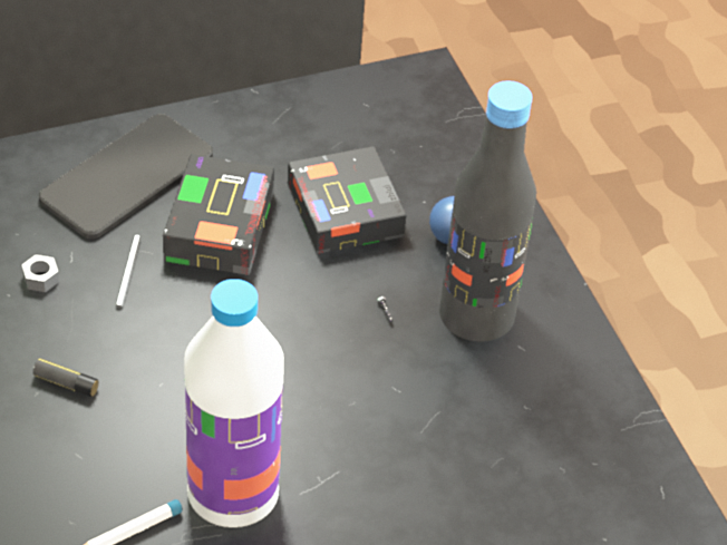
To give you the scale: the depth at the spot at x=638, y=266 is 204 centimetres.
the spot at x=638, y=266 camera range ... 204 centimetres
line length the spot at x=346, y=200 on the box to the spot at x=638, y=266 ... 94 centimetres
